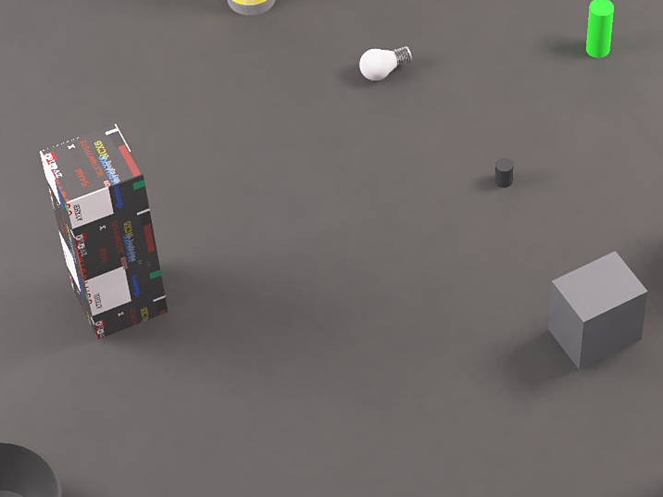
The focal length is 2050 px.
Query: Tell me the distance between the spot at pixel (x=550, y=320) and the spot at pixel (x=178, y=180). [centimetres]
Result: 40 cm
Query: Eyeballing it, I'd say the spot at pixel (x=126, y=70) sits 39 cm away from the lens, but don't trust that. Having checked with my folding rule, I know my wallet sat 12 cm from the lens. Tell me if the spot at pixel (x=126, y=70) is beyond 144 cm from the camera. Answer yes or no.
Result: yes
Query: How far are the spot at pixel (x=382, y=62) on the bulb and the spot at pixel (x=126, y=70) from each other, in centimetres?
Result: 26 cm
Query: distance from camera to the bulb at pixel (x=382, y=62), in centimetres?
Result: 206 cm
